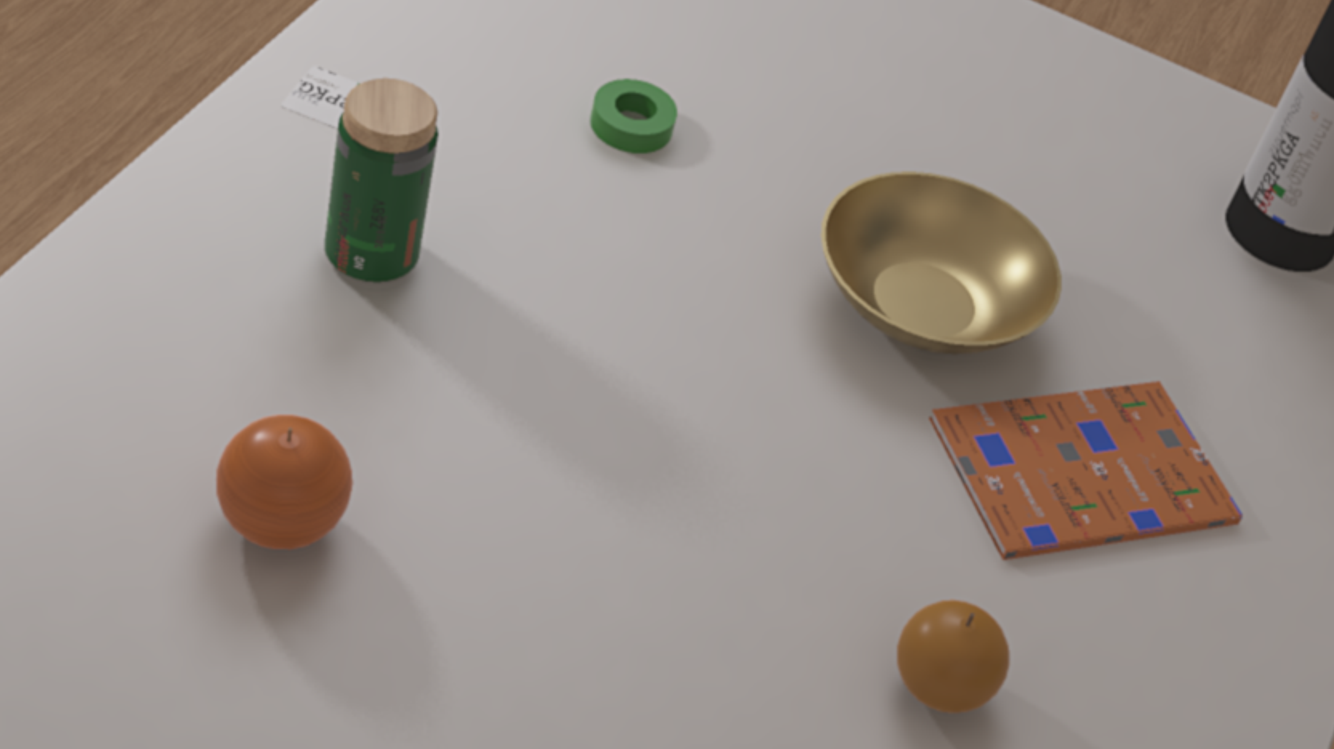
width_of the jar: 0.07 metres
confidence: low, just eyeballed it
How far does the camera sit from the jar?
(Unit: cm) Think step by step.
True size ≈ 6.2 cm
Edges: (332, 173), (429, 186)
Size in pixels = √((429 - 332)² + (186 - 173)²) = 98 px
Focal length ≈ 2220 px
Depth = focal length × true size / size in pixels = 2220 × 6.2 / 98 = 140.4 cm
